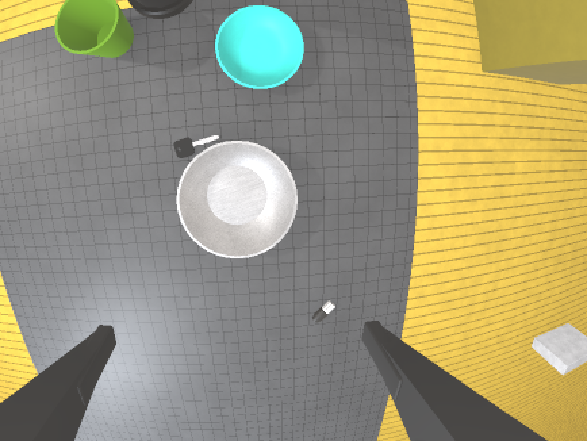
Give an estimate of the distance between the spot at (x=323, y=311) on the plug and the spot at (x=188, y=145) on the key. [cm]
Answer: approximately 28.5 centimetres
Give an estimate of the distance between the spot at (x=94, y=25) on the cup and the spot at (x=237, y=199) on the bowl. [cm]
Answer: approximately 28.1 centimetres
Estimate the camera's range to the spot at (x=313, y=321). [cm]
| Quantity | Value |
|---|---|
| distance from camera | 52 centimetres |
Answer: 52 centimetres
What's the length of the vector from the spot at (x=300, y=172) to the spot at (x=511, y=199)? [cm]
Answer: approximately 154.1 centimetres
